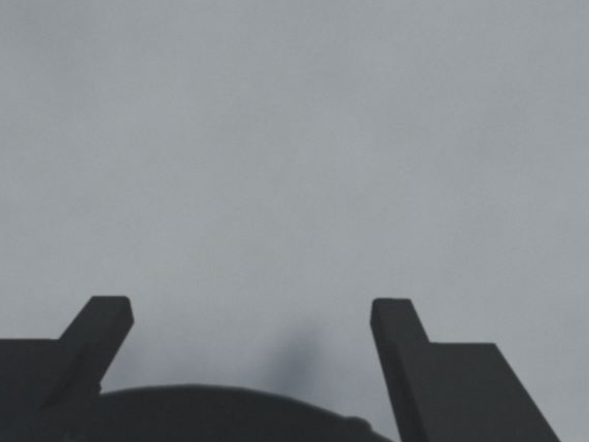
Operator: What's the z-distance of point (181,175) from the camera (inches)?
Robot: 4.8 in.
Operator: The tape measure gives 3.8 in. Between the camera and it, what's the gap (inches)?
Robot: 3.8 in.
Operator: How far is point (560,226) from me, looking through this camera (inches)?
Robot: 4.1 in.
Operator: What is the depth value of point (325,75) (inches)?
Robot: 3.5 in.
